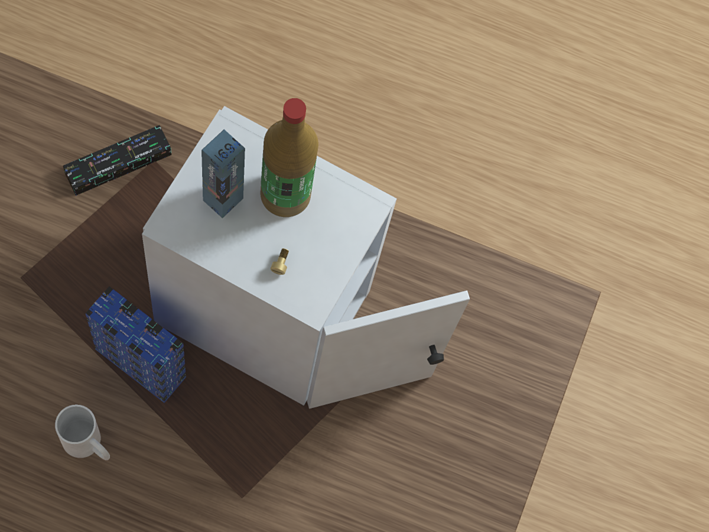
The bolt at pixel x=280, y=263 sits 2.24 m from the camera.
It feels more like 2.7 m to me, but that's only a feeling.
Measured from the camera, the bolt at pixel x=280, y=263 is 2.24 m away.
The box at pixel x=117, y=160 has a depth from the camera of 2.74 m.
